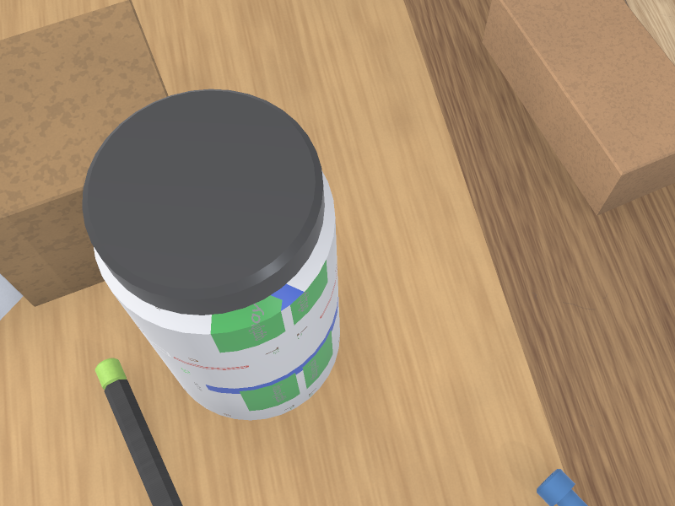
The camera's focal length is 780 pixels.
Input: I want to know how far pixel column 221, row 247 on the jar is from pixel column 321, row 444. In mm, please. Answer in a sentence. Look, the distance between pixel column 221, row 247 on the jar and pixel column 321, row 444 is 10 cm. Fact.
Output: Measured in 3D, the distance from pixel column 221, row 247 on the jar to pixel column 321, row 444 is 100 mm.
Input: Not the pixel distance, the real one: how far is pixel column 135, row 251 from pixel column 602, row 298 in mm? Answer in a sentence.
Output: The segment joining pixel column 135, row 251 and pixel column 602, row 298 has a length of 159 mm.
